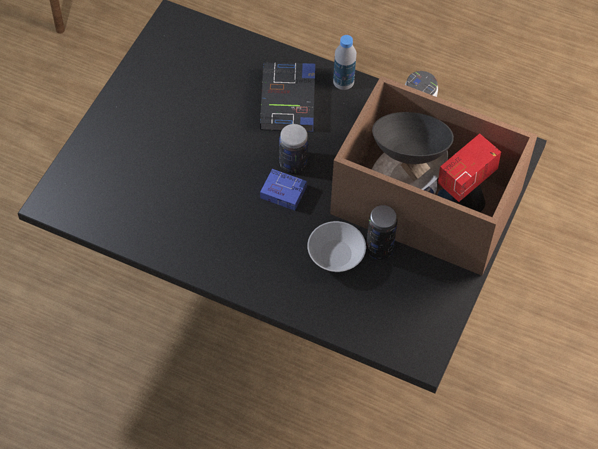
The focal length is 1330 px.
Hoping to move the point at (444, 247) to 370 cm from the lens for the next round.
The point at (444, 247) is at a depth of 300 cm.
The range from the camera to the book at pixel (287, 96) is 325 cm.
